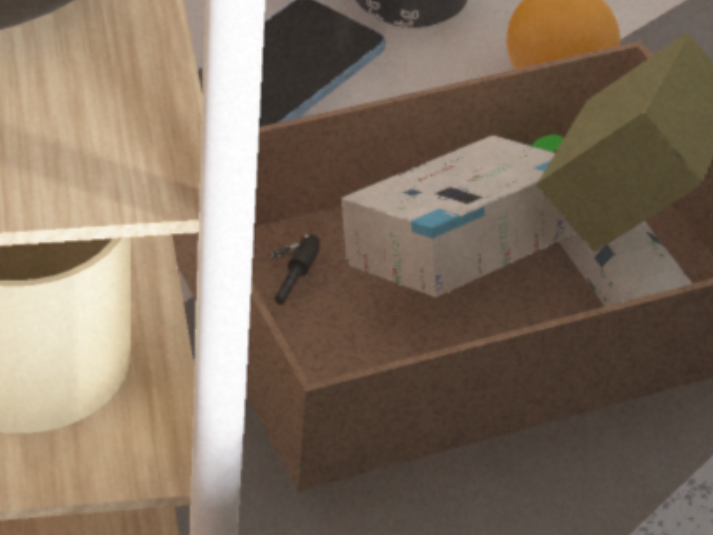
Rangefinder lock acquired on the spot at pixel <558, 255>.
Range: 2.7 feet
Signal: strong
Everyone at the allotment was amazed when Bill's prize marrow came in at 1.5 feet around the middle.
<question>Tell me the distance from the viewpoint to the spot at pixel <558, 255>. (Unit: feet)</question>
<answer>2.7</answer>
